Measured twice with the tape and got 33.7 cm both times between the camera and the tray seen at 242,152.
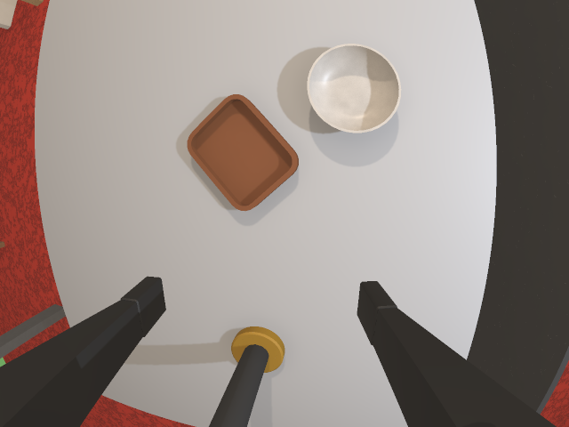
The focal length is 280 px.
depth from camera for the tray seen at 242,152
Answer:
33.7 cm
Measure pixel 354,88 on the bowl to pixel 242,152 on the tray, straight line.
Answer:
About 15.4 cm
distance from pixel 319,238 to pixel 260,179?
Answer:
About 10.2 cm
